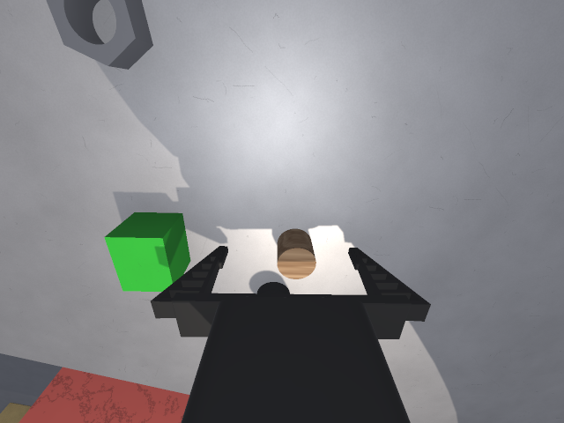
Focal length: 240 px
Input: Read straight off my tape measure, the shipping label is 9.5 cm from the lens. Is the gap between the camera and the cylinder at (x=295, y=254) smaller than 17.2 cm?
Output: Yes.
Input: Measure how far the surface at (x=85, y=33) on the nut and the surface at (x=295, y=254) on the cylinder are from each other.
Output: Roughly 15.1 cm.
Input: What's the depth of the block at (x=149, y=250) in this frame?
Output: Roughly 13.6 cm.
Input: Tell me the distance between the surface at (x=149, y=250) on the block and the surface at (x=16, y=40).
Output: Roughly 12.2 cm.
